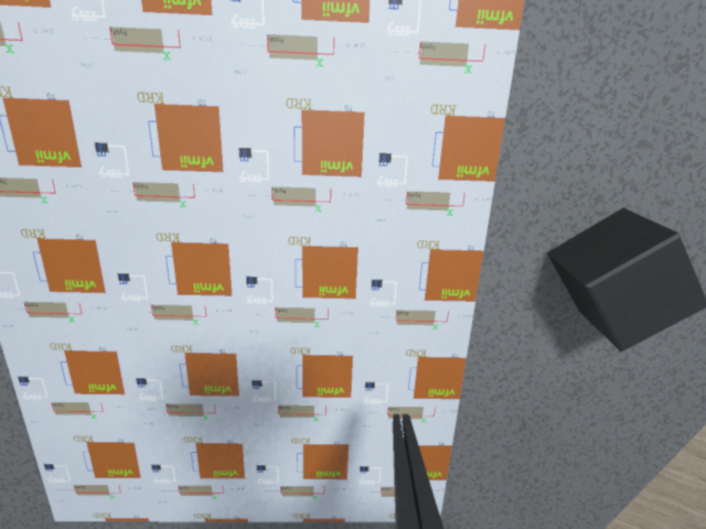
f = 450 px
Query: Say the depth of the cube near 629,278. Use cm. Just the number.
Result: 15.8
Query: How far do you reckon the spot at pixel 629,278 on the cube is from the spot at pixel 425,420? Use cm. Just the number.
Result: 11.6
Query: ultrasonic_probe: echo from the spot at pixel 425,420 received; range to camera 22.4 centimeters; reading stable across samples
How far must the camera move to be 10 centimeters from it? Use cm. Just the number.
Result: 12.4
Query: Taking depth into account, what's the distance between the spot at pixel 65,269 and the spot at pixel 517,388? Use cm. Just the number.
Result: 21
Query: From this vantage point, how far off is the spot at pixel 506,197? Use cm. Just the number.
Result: 18.1
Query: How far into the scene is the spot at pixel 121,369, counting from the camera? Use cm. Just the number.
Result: 20.7
